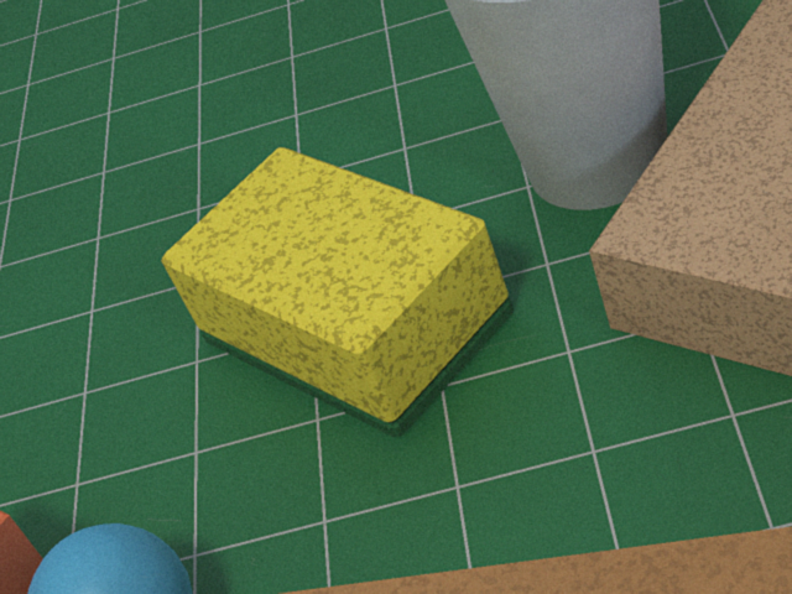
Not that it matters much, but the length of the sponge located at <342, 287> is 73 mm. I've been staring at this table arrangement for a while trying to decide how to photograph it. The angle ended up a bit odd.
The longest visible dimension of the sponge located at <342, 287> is 73 mm.
